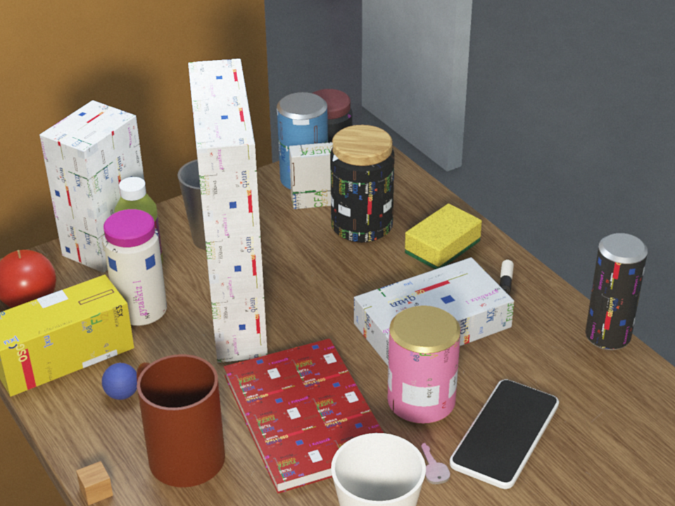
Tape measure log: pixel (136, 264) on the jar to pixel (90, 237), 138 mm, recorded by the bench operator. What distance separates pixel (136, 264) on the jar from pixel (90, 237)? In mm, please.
138 mm
